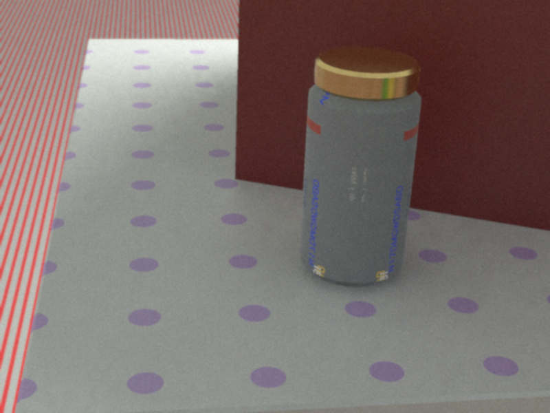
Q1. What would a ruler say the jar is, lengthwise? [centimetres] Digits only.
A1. 13.4

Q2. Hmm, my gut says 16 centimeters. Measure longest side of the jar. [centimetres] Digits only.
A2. 13.4

